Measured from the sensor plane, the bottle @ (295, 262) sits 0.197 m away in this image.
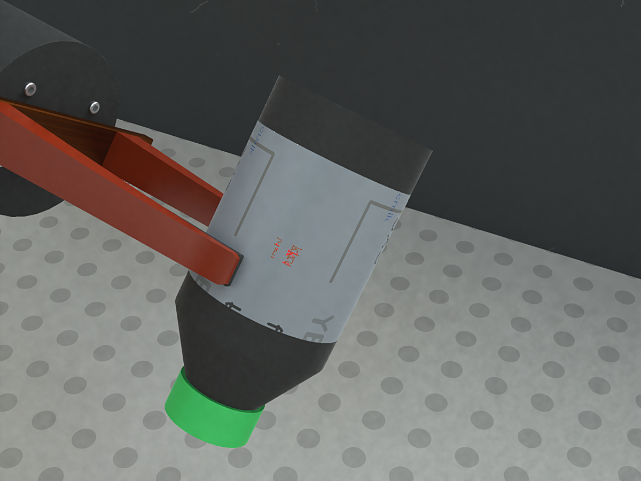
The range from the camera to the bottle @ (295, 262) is 0.197 m.
